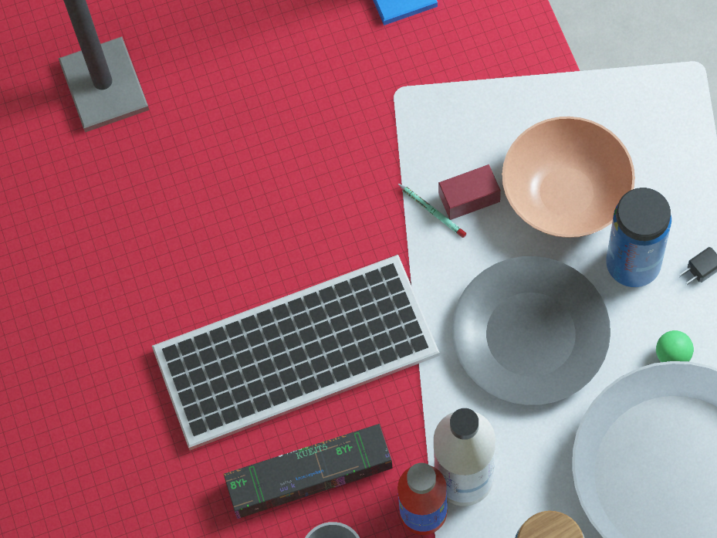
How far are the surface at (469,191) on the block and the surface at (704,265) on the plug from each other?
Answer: 0.28 m
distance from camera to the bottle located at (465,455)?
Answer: 2.14 m
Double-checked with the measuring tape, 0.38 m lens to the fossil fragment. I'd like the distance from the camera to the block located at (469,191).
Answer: 2.4 m
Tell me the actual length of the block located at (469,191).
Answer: 0.07 m
